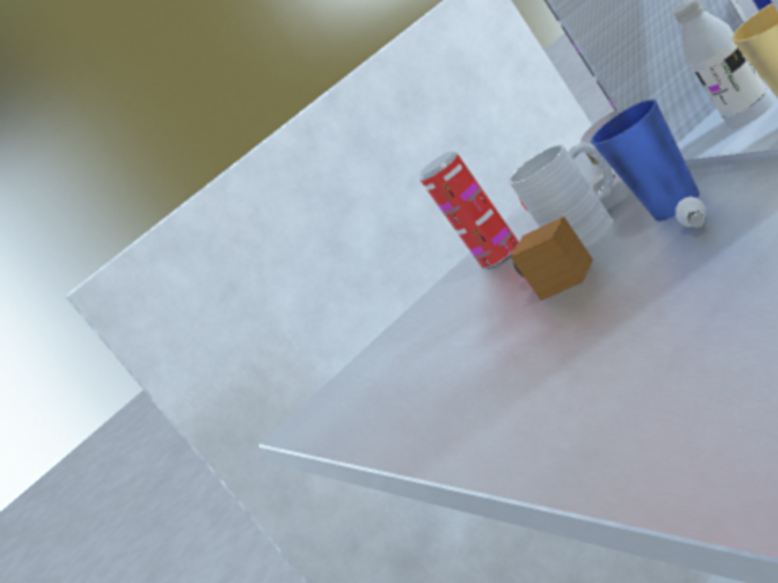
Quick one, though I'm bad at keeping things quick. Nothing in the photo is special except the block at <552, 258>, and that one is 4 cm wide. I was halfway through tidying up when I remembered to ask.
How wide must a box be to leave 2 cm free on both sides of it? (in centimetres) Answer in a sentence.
That comes to 8 cm.

